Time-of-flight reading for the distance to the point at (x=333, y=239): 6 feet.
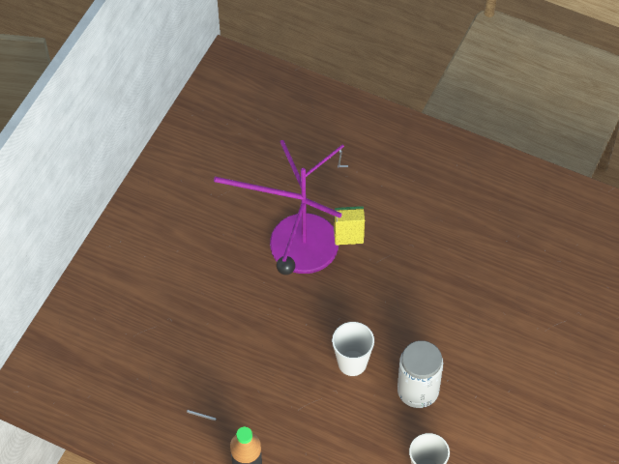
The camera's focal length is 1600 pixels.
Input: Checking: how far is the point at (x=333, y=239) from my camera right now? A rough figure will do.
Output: 6 feet
